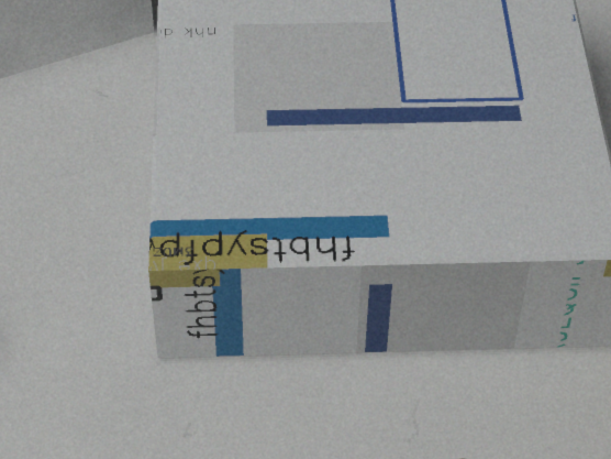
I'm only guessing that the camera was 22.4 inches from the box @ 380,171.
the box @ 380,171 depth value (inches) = 11.9
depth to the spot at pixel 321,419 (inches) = 11.8
